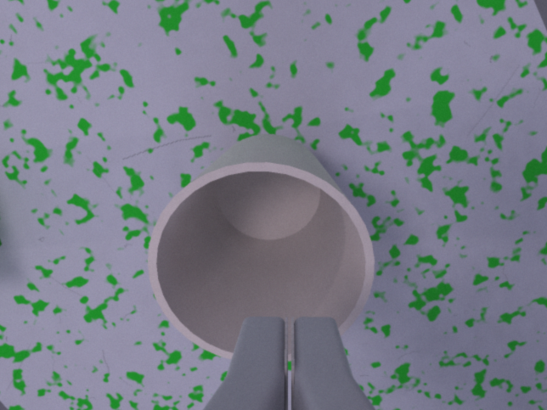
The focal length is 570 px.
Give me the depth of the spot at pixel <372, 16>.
0.24 m
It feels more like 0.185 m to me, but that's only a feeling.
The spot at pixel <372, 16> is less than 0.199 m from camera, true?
no
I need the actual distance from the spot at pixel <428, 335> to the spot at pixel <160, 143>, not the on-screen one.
0.167 m
